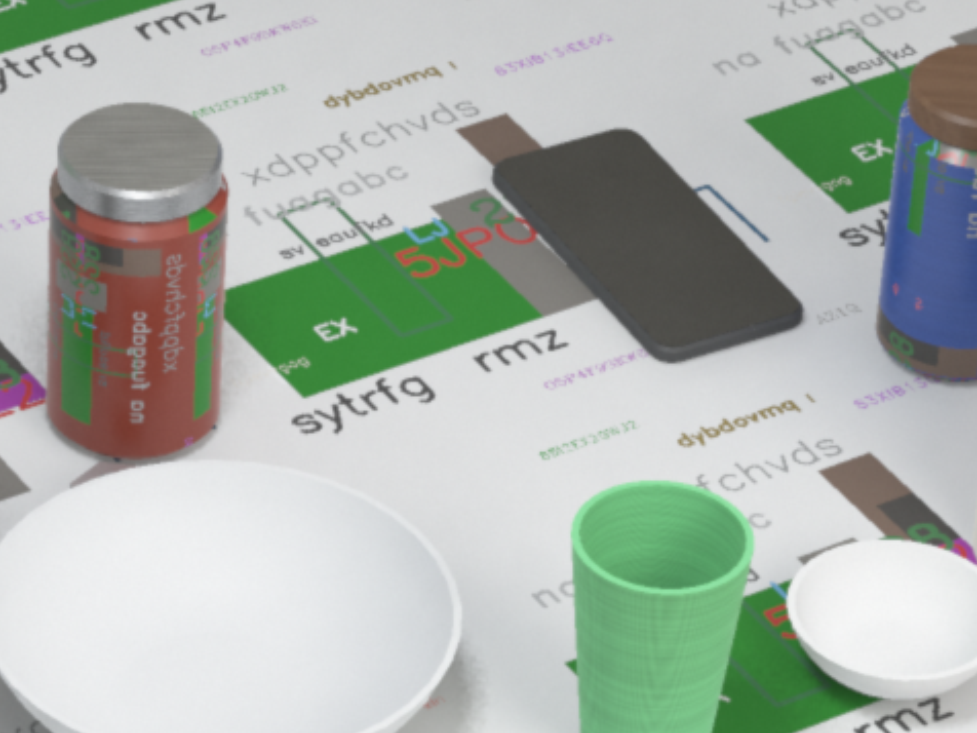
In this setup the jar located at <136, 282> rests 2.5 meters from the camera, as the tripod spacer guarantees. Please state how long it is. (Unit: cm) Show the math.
Distance from the camera = 250.0 cm (from the question)
Edges: (131, 459), (141, 104)
Apparent size = sqrt((141 - 131)^2 + (459 - 104)^2) = 355 px
Focal length: about 6770 px
True size = distance from the camera * apparent size / focal length = 250.0 * 355 / 6770 = 13.1 cm
